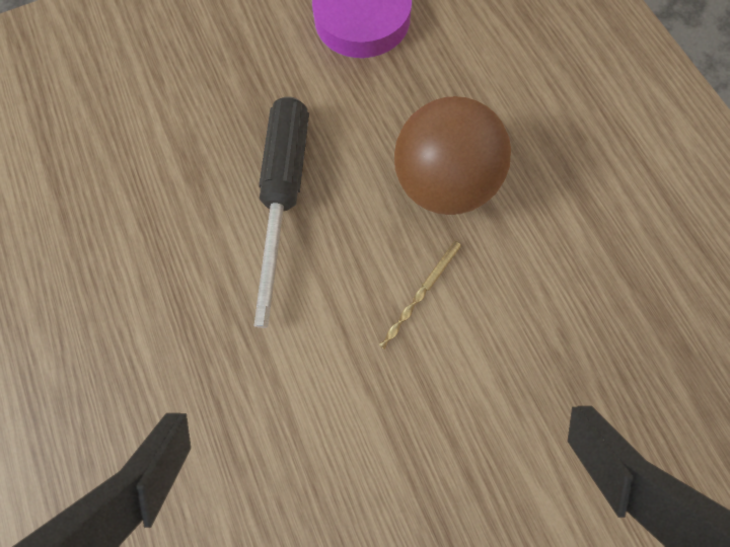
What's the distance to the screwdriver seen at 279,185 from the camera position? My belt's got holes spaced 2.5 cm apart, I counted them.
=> 24.8 cm
